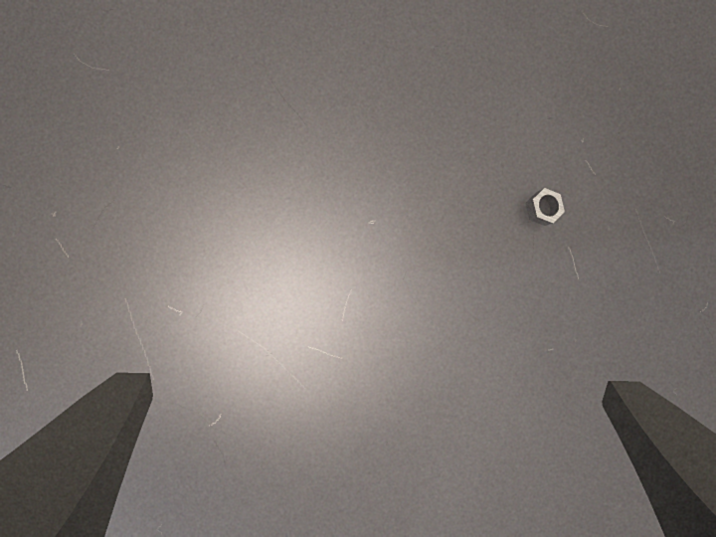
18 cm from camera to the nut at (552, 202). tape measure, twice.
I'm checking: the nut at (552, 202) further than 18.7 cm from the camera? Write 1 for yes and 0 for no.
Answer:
0
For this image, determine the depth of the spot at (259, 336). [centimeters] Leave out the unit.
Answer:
15.8
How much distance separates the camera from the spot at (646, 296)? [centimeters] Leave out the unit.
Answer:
18.6
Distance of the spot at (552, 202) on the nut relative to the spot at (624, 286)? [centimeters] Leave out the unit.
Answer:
3.5
